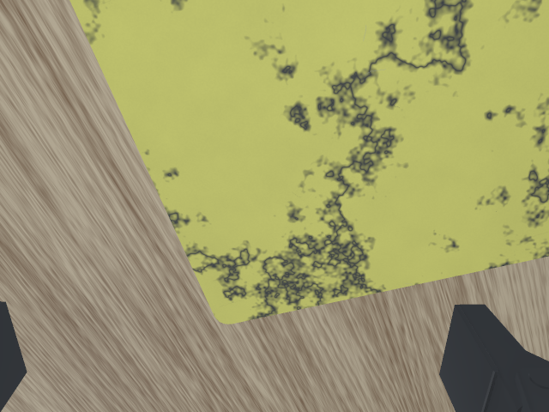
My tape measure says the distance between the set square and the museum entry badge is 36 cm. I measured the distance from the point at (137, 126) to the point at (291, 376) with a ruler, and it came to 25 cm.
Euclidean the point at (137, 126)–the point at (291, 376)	25 cm
